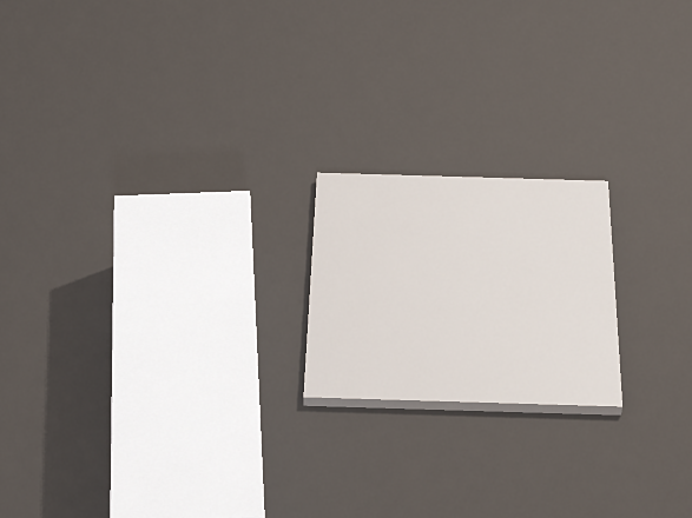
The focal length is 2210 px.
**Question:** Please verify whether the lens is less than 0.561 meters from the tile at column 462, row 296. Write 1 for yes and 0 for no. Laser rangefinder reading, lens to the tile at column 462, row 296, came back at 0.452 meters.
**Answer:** 1

